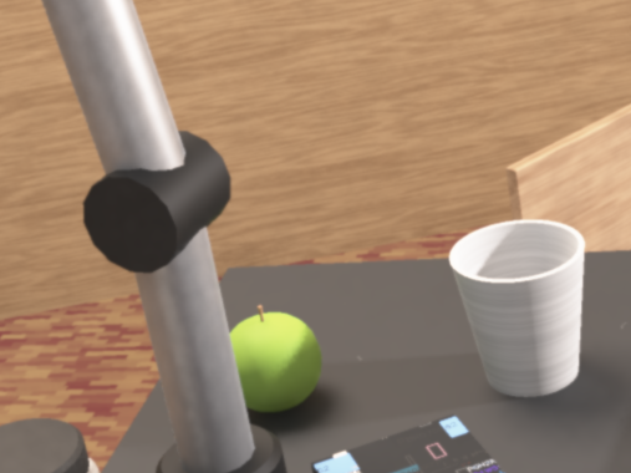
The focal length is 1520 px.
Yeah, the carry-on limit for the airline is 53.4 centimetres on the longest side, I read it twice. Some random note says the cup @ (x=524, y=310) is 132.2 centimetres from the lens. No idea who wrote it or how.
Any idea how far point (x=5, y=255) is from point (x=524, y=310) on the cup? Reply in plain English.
A string stretched from point (x=524, y=310) on the cup to point (x=5, y=255) would measure 228.9 centimetres.

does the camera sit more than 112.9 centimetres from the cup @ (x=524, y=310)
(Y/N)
N

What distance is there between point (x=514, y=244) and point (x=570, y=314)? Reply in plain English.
From point (x=514, y=244) to point (x=570, y=314) it is 6.7 centimetres.

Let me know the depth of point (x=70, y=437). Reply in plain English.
The range from the camera to point (x=70, y=437) is 66.7 centimetres.

